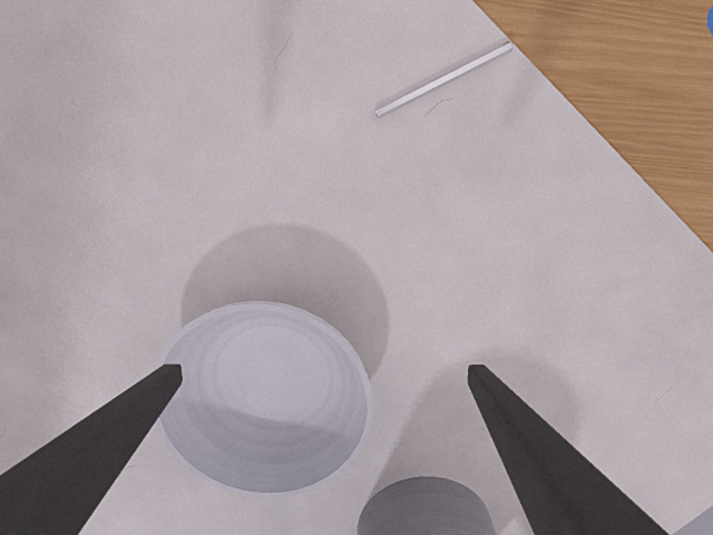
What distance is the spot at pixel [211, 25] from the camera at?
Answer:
The distance between the lens and the spot at pixel [211, 25] is 0.179 m.
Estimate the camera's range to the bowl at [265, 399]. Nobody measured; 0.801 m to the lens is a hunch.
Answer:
Relative to the camera, the bowl at [265, 399] sits at a depth of 0.226 m.
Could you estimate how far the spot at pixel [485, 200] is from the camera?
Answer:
The camera sees the spot at pixel [485, 200] at a depth of 0.199 m.
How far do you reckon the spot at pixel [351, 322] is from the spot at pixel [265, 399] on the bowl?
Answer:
The 3D distance between the spot at pixel [265, 399] on the bowl and the spot at pixel [351, 322] comes to 0.066 m.
